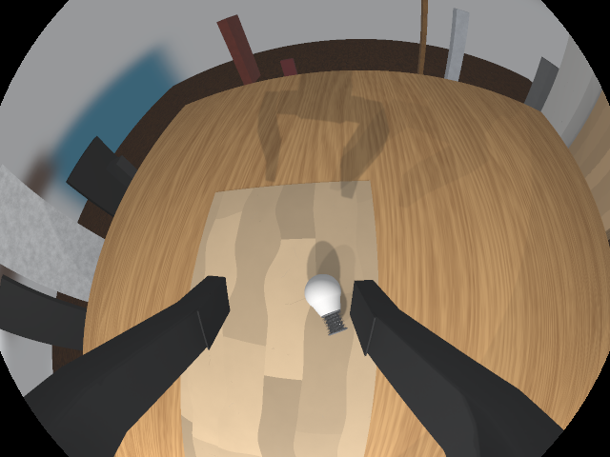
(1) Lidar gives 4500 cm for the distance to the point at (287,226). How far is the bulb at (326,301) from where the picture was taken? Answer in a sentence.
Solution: It's 14.7 cm away.
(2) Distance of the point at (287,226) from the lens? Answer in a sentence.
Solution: Roughly 21.3 cm. The 4500 cm figure must have the wrong number or unit.
